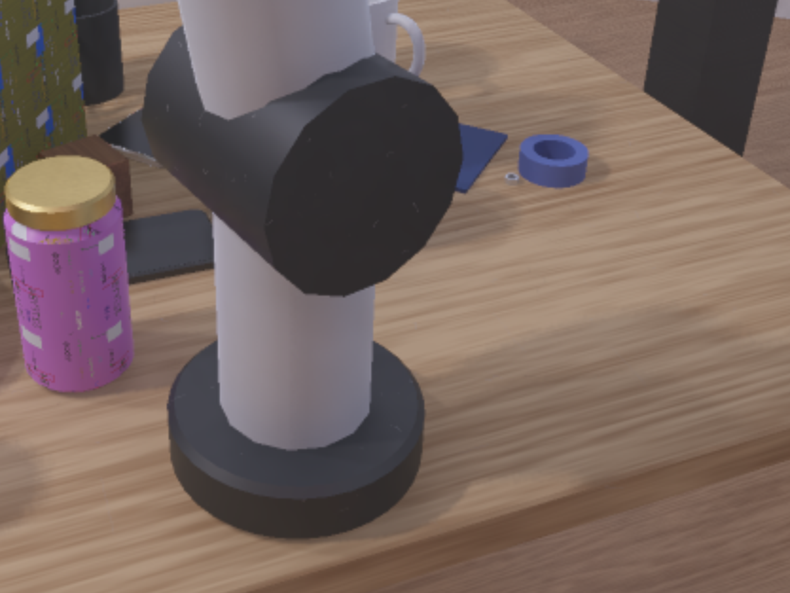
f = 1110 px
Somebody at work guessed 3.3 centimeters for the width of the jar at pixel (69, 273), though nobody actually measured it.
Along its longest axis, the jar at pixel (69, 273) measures 13.4 centimeters.
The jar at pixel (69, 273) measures 6 centimeters across.
